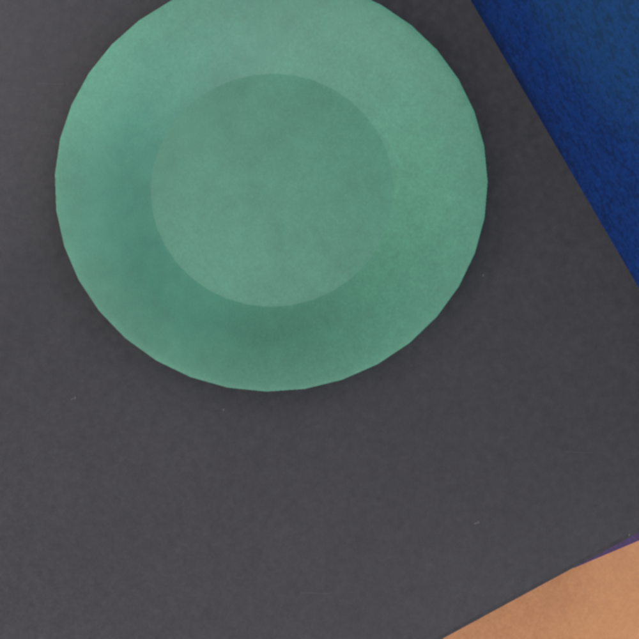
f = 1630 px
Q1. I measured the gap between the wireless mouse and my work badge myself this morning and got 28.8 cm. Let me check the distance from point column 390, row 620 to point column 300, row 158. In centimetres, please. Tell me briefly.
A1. A string stretched from point column 390, row 620 to point column 300, row 158 would measure 24.9 cm.

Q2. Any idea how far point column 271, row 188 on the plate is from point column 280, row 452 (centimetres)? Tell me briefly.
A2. Point column 271, row 188 on the plate and point column 280, row 452 are 14.2 cm apart.

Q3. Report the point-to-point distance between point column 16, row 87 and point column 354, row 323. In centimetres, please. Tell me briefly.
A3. The straight-line distance between point column 16, row 87 and point column 354, row 323 is 22.7 cm.

